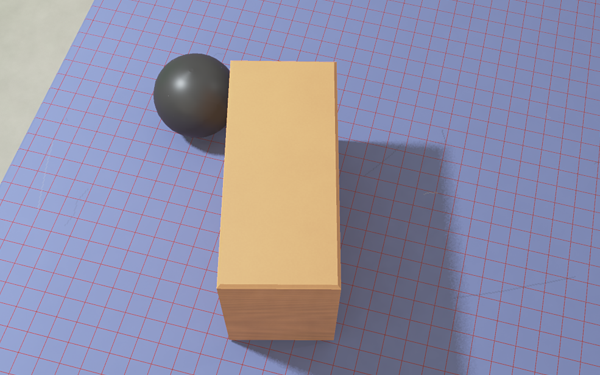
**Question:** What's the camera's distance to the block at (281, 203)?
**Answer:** around 12.8 inches

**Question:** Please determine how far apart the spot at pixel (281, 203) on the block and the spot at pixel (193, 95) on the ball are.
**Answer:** around 3.7 inches

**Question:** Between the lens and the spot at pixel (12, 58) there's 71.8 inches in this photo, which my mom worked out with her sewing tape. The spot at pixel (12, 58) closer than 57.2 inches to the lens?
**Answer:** no

